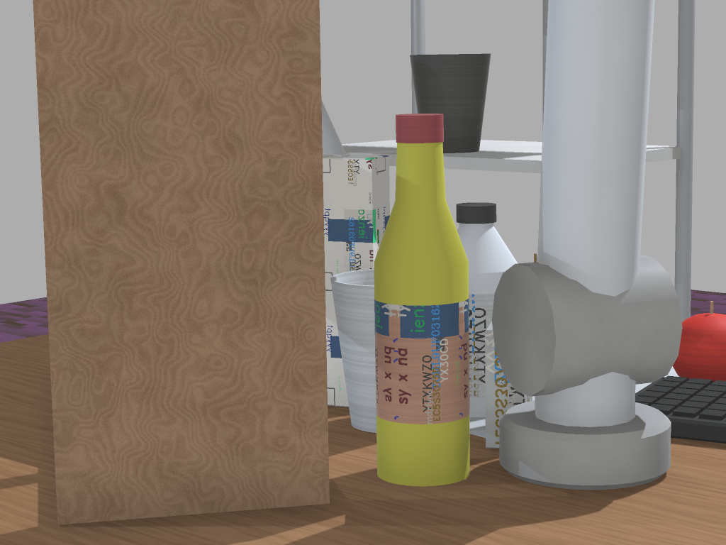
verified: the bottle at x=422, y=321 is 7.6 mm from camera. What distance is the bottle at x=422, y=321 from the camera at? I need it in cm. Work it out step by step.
7.6 mm can't be right, so I'll go by the picture.
Physical size ≈ 23.2 cm
Edge pixels: (419, 113), (423, 485)
Apparent size = √((423 − 419)² + (485 − 113)²) = 372 px
Focal length ≈ 1510 px
Depth = focal length × physical size / apparent size = 1510 × 23.2 / 372 = 94.2 cm
